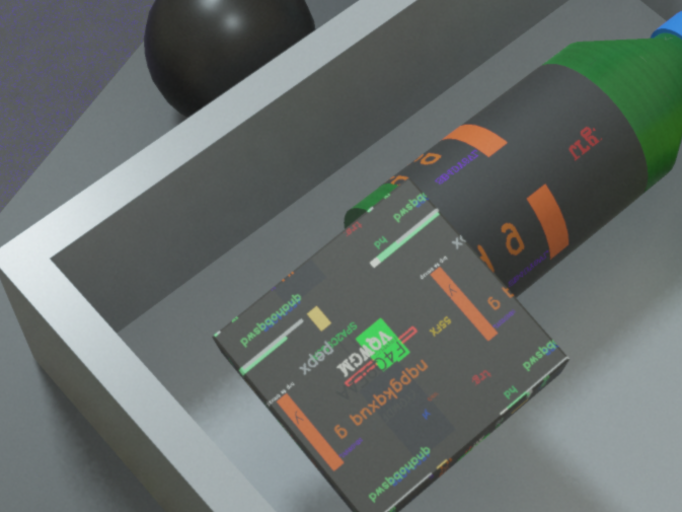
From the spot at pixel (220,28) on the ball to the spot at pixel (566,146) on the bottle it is 5 inches.
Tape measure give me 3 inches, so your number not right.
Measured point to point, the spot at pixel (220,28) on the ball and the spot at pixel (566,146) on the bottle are 3 inches apart.
